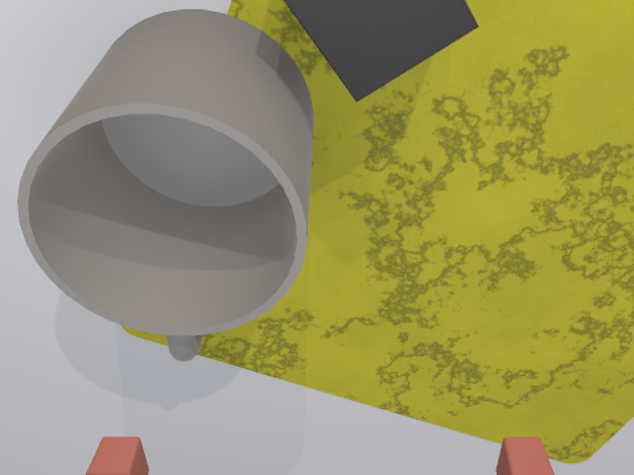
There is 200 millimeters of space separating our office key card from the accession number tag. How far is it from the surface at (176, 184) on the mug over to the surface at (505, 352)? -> 184 millimeters.
